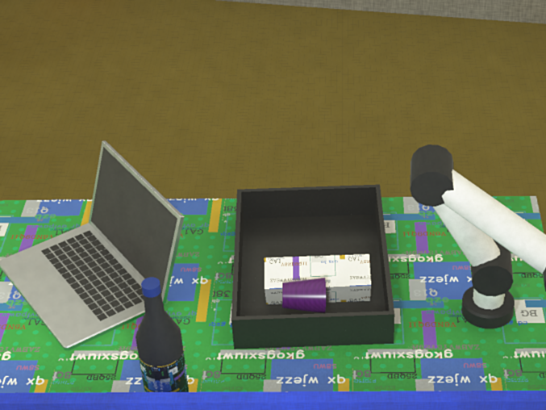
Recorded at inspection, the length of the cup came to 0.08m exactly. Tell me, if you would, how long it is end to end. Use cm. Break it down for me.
Physical size = 8.0 cm (given)
No estimate is needed, so the answer is 8.0 cm.
